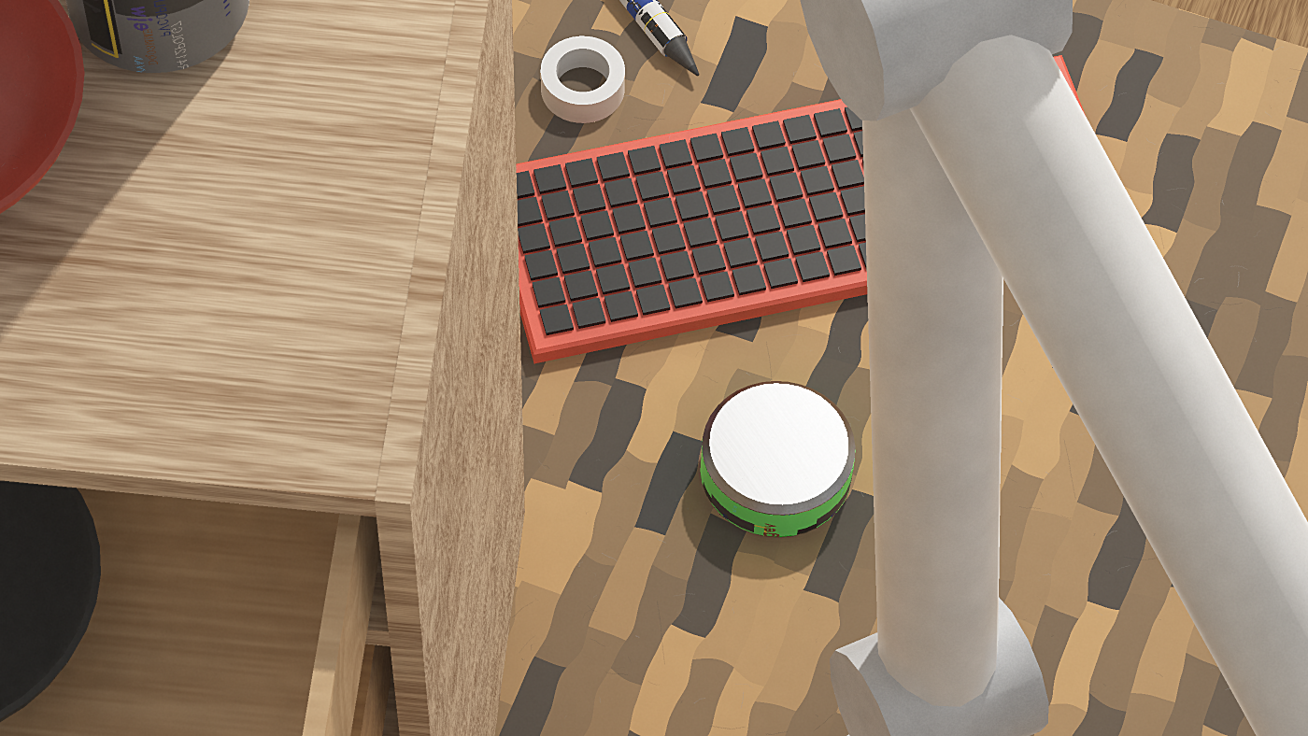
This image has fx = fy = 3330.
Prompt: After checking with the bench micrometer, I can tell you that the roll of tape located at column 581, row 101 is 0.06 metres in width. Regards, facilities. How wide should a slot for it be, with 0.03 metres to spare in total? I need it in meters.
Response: 0.09

